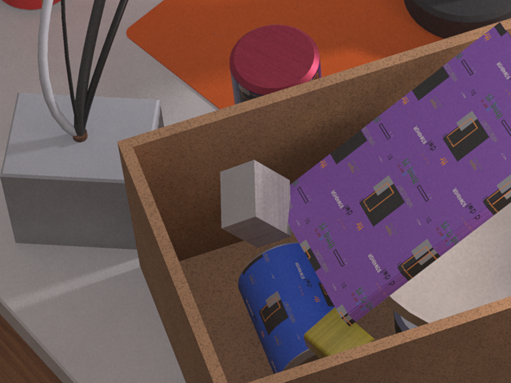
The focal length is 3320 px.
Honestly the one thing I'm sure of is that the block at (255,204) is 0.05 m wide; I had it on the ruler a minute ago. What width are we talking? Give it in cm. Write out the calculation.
True size = 5.0 cm, as given
So the width is 5.0 cm.
